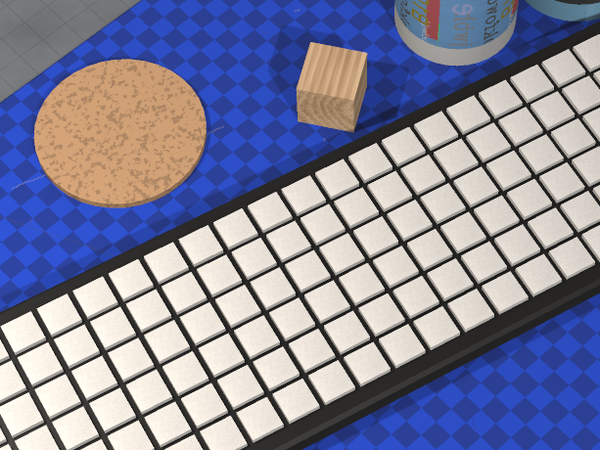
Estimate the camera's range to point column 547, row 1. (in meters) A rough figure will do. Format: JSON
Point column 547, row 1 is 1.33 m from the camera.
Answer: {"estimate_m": 1.33}
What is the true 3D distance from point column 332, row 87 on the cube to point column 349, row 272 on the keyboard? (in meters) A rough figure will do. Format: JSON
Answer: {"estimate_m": 0.13}
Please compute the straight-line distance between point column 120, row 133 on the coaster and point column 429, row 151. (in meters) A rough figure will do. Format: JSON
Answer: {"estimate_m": 0.21}
